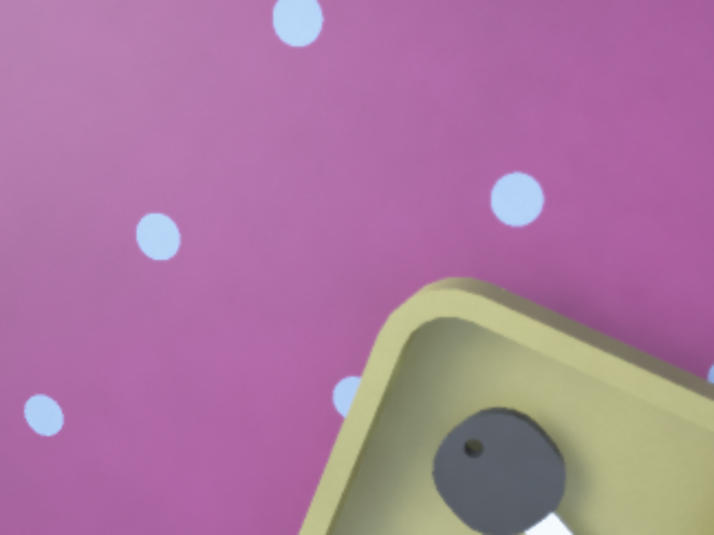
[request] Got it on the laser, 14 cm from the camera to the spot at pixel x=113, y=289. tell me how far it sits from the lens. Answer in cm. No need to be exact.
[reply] 14 cm
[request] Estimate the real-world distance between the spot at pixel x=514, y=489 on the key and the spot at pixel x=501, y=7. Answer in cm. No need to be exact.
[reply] 8 cm
